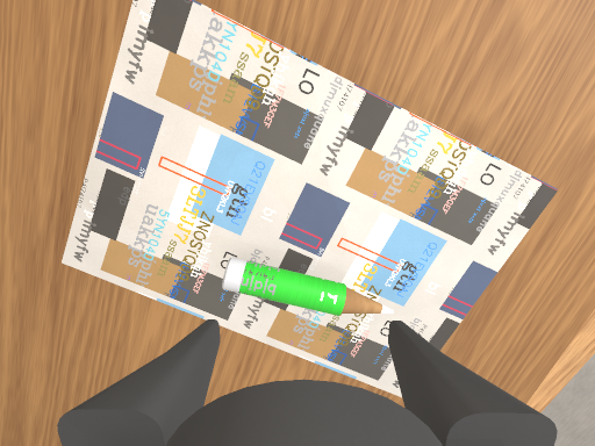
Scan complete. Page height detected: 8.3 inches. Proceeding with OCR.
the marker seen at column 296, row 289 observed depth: 6.9 inches.
